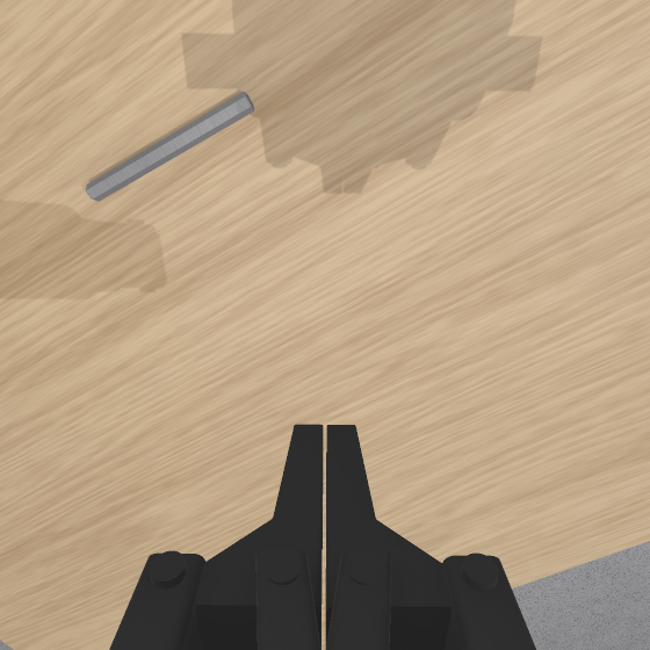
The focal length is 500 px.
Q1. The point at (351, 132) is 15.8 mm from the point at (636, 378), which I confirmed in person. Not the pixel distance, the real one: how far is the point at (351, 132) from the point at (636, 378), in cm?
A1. About 15.8 centimetres, going by the photo. Is 15.8 mm a typo?

